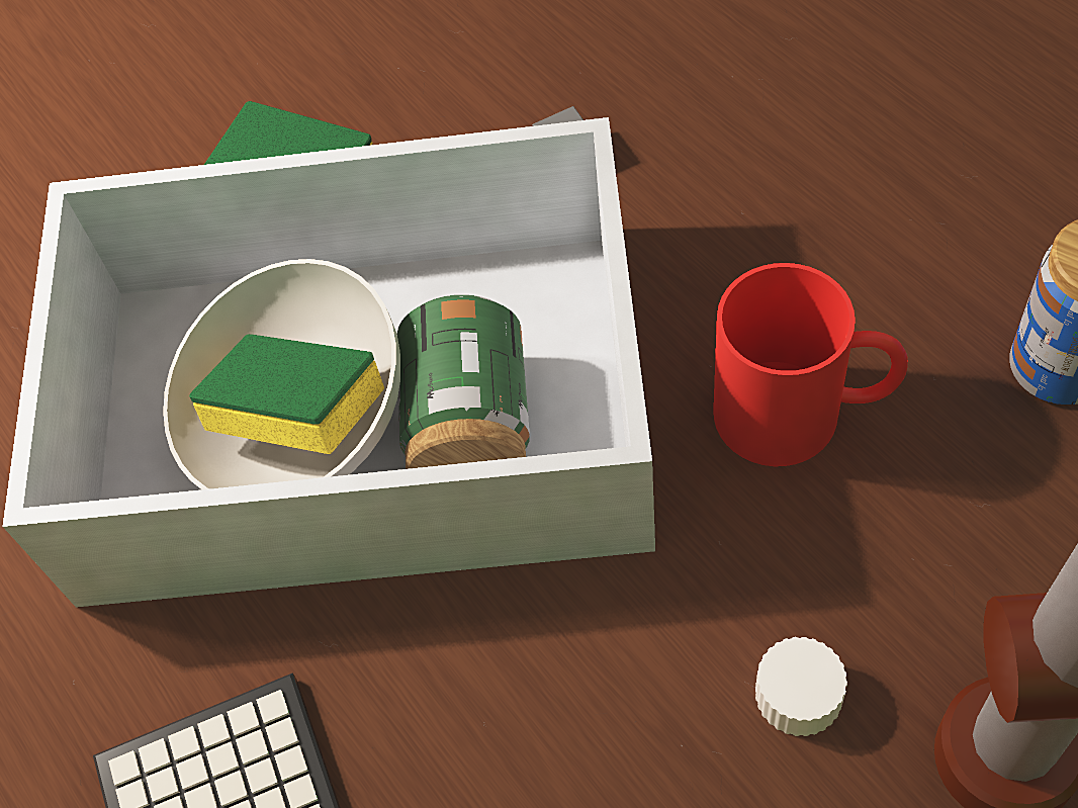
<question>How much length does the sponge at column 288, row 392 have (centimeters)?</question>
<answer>11 cm</answer>
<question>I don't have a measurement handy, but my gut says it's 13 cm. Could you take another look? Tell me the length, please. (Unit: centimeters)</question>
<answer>11 cm</answer>
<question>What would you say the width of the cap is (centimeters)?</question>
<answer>5 cm</answer>
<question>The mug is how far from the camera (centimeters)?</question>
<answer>95 cm</answer>
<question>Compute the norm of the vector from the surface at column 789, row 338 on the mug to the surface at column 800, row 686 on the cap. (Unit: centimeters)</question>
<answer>24 cm</answer>
